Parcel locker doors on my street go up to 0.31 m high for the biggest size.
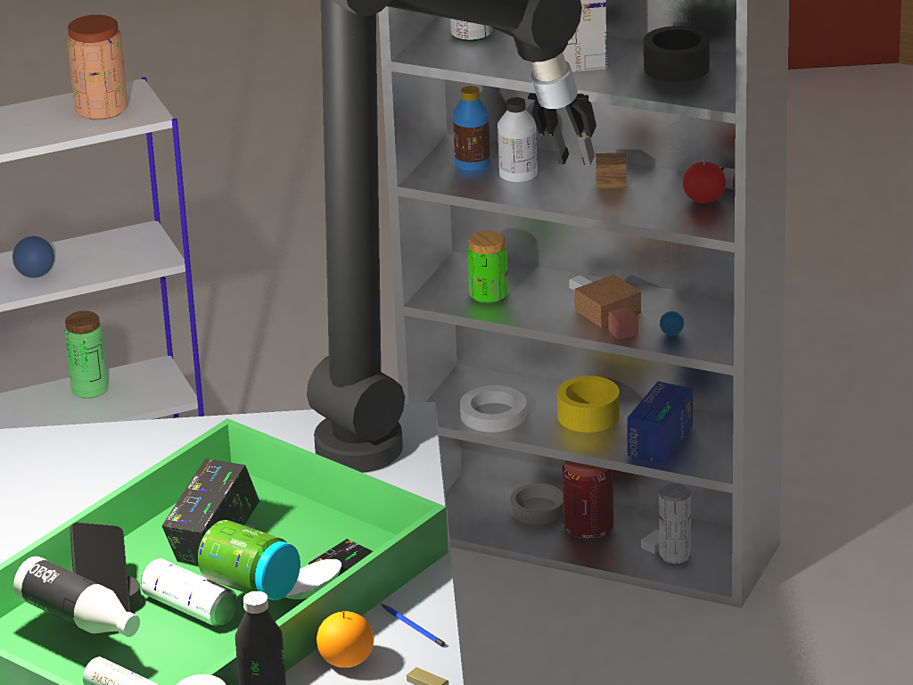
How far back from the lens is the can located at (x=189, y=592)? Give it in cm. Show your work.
True span ≈ 5.2 cm
Edge pixels: (181, 610), (197, 574)
Apparent span = sqrt((197 - 181)^2 + (610 - 574)^2) = 39 px
Focal length ≈ 3170 px
Distance from the camera = focal length * true span / apparent span = 3170 * 5.2 / 39 = 422.7 cm
